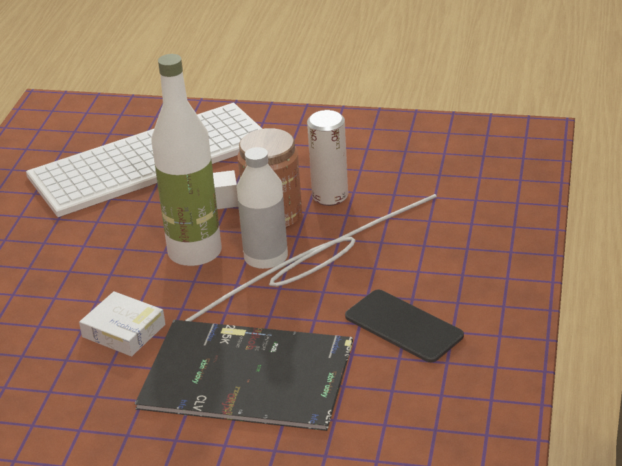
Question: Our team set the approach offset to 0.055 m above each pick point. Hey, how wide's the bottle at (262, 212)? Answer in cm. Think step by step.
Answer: Distance ≈ 179.8 cm
Opposite edges: (239, 209), (283, 206)
Span in the image = √((283 − 239)² + (209 − 206)²) = 44 px
Focal length ≈ 1340 px
Physical span = distance × span in the image ÷ focal length = 179.8 × 44 ÷ 1340 = 5.9 cm
